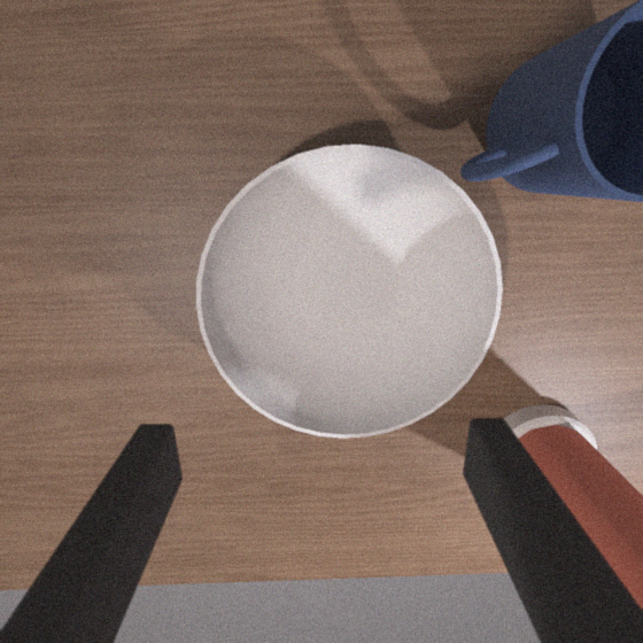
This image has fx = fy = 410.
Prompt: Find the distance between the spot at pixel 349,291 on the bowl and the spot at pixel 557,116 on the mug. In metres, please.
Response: 0.167

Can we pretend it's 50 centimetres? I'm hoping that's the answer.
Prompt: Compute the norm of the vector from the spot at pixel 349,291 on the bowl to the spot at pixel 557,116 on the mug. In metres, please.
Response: 0.167

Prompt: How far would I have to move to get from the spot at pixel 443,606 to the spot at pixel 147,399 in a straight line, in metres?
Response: 1.892

